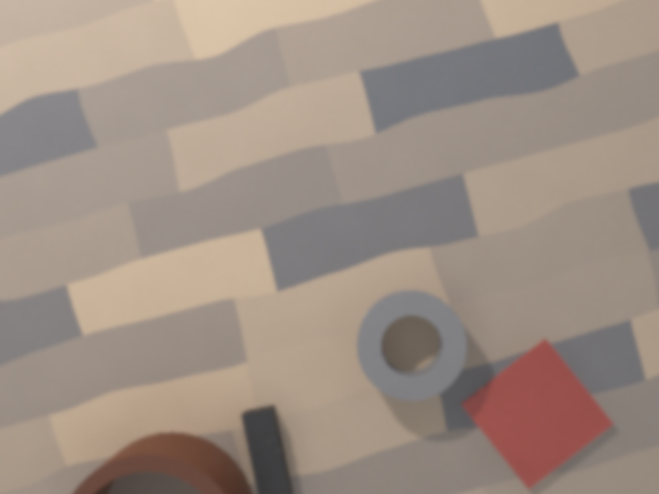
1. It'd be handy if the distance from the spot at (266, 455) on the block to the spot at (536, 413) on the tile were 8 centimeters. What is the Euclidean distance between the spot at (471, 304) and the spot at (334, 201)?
I get 9.3 centimeters.
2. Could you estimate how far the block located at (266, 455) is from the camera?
Roughly 42.9 centimeters.
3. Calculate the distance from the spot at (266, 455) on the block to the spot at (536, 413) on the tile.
That's roughly 14.7 centimeters.
